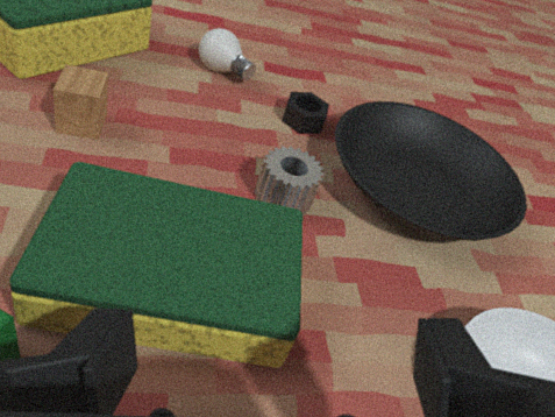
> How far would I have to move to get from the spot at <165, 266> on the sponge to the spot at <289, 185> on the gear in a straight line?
roughly 80 millimeters
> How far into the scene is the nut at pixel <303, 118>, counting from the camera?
That's 305 millimeters.
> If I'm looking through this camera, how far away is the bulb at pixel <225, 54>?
Its depth is about 321 millimeters.
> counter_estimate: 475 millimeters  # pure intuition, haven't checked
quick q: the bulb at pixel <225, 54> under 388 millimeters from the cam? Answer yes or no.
yes
